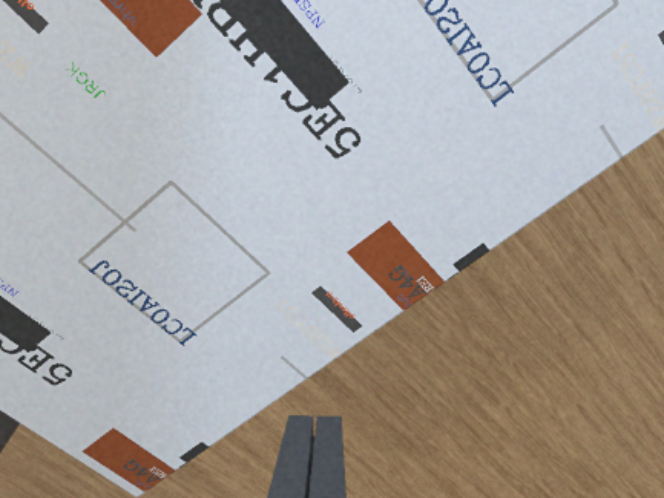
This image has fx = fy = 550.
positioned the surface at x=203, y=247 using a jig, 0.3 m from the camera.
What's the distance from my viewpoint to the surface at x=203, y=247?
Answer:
Depth: 0.3 m.
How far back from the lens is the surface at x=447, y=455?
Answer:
The depth is 2.07 m.
